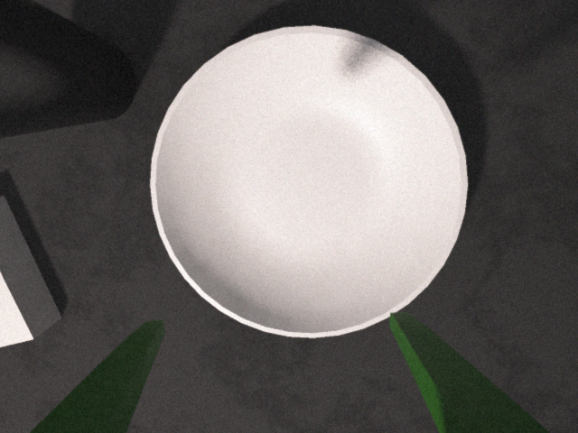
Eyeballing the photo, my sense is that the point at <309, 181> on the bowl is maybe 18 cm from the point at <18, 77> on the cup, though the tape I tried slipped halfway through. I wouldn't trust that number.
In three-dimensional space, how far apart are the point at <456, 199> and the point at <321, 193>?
roughly 7 cm
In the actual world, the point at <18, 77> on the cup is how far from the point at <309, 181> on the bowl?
roughly 15 cm
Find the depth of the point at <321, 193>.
roughly 22 cm
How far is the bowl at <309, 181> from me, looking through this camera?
roughly 22 cm
